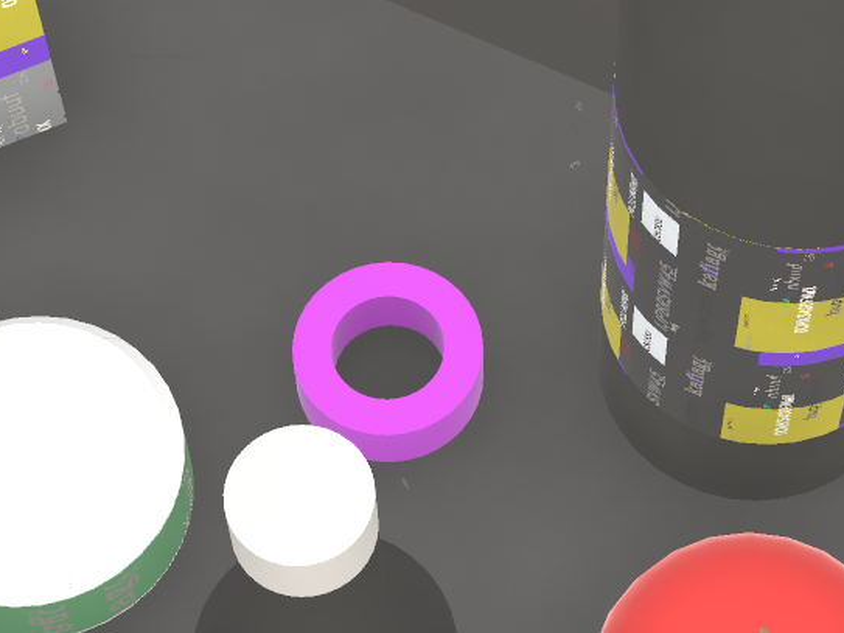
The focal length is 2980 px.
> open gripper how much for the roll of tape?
53 millimetres
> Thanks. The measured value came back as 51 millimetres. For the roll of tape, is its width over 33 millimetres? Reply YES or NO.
YES
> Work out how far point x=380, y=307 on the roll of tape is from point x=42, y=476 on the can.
107 millimetres
